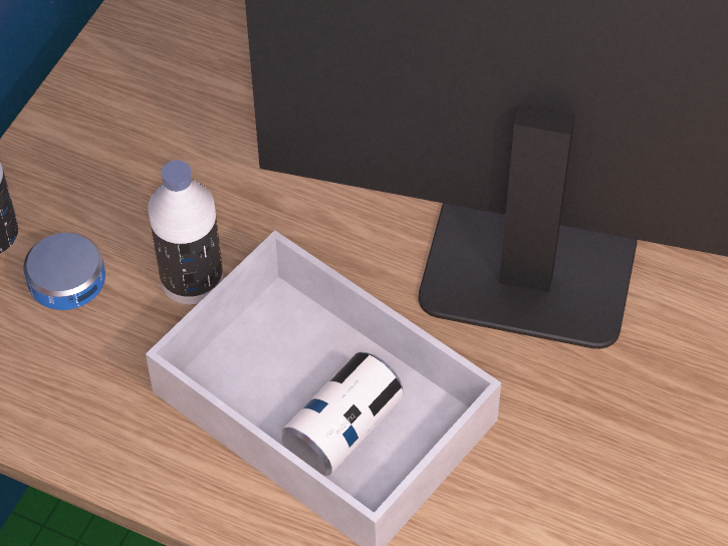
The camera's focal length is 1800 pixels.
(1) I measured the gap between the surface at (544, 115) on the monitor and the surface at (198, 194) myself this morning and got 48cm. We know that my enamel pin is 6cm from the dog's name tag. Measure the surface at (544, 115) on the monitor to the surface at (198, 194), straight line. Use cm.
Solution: It comes to 48cm.
